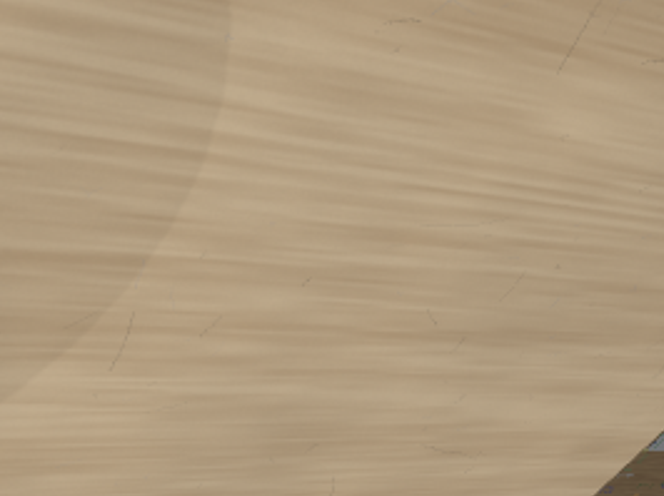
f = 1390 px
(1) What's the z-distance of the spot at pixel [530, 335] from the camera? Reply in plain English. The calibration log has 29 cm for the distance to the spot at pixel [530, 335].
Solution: Relative to the camera, the spot at pixel [530, 335] sits at a depth of 29 cm.
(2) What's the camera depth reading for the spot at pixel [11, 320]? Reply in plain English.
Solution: The z-distance from the camera to the spot at pixel [11, 320] is 20.8 cm.
